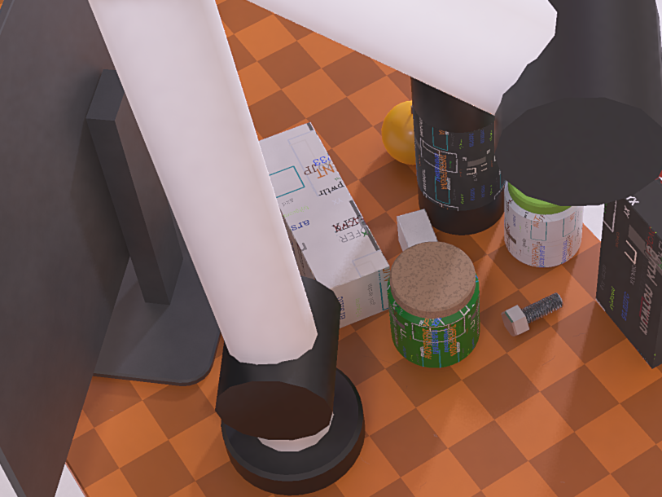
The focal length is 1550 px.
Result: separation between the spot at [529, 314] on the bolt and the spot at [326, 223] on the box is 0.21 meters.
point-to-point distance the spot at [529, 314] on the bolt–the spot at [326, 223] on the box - 0.21 meters.
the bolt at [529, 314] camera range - 1.46 meters.
